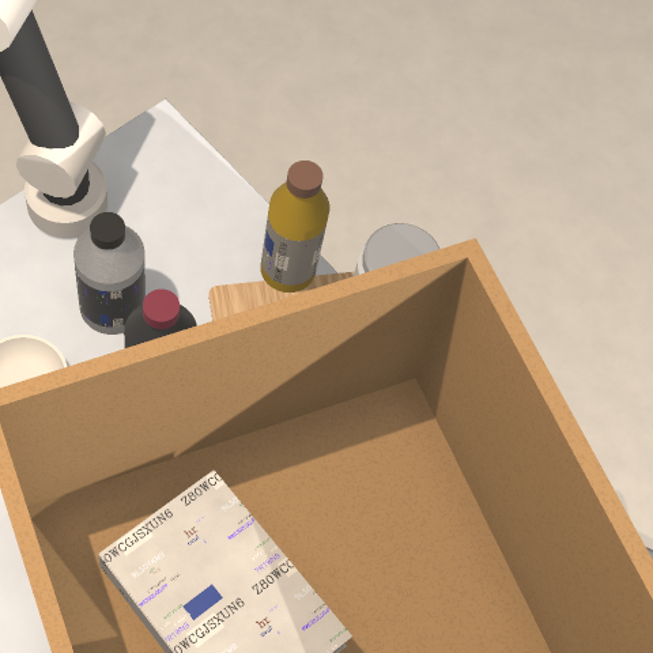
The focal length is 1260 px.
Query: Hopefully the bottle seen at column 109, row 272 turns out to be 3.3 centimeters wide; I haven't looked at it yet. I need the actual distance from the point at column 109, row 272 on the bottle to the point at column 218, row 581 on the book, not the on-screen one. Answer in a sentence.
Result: It comes to 27.6 centimeters.
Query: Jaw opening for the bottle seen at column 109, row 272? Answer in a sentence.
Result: My estimate is 6 centimeters.
